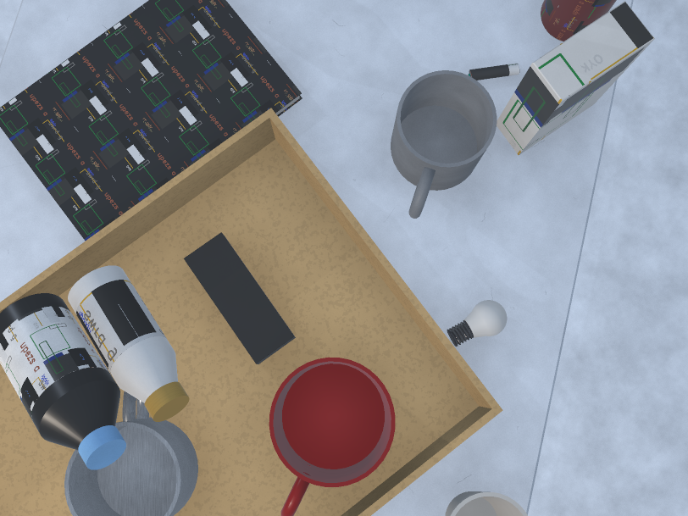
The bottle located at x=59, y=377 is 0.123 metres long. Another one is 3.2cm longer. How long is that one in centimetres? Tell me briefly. It works out to 15.5cm.
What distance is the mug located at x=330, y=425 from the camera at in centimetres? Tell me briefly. The depth is 69.2cm.
